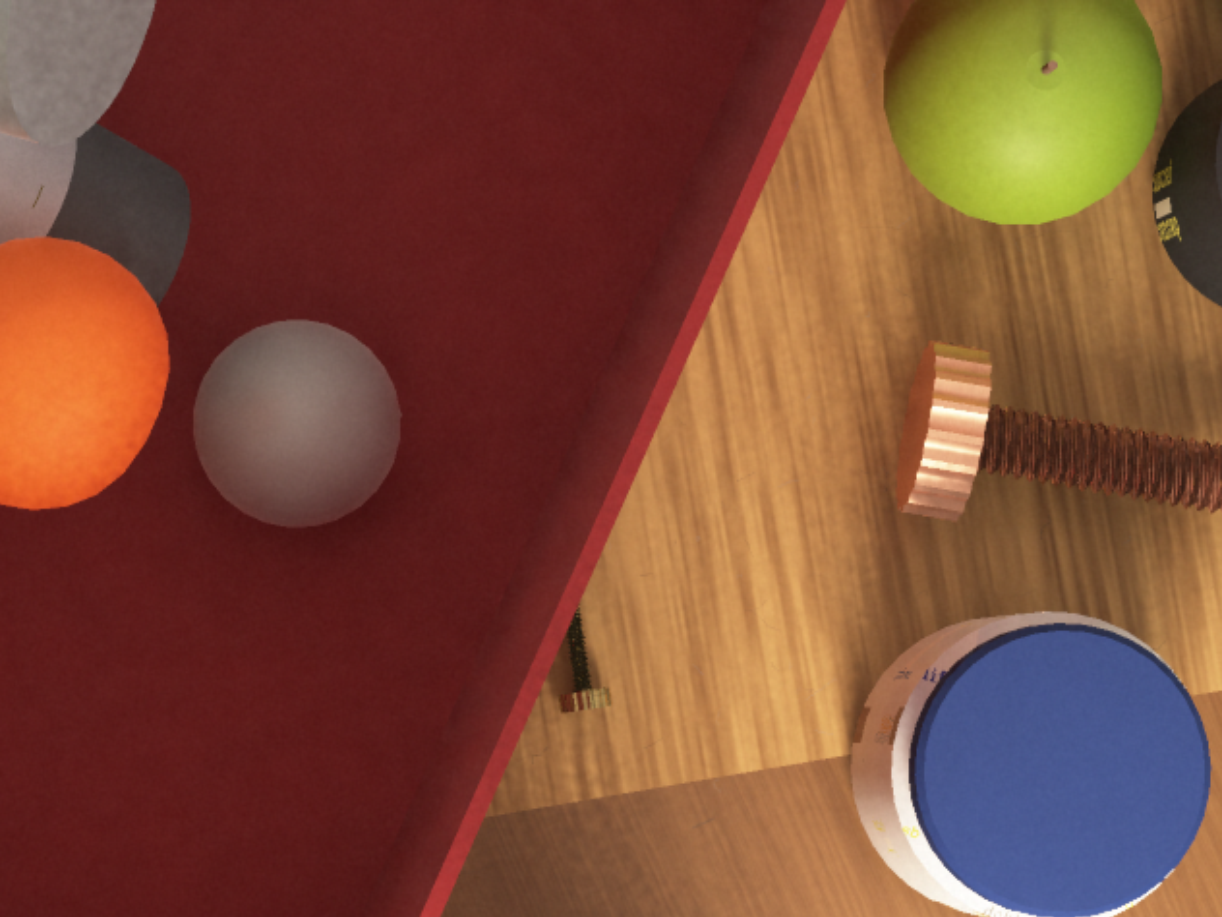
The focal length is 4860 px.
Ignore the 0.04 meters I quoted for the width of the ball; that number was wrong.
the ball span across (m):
0.06
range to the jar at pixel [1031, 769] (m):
1.26
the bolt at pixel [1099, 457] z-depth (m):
1.33
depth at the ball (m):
1.3
